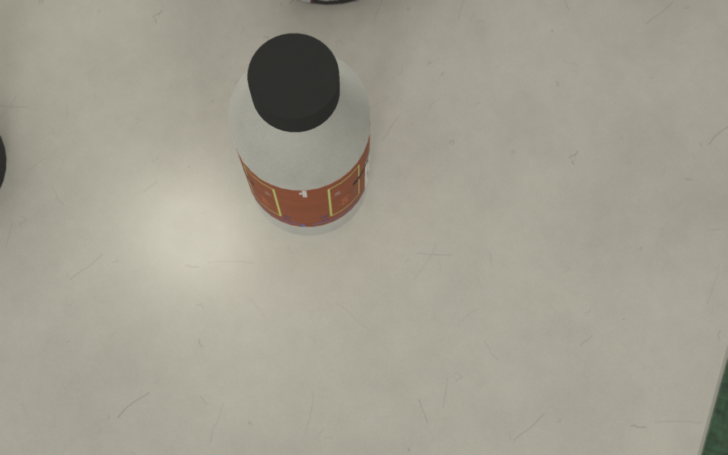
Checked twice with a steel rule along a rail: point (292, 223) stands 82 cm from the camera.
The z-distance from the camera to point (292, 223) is 82 cm.
